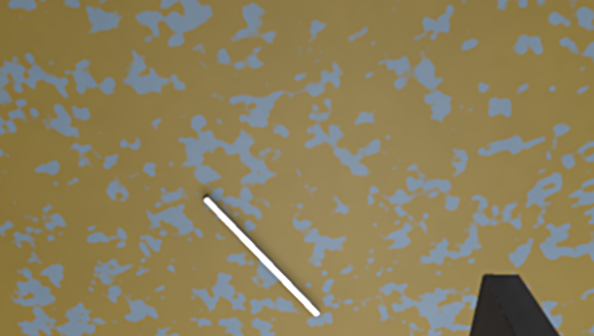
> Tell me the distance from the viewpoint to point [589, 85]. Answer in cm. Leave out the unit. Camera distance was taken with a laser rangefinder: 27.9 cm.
27.9
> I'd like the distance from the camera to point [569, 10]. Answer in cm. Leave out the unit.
26.2
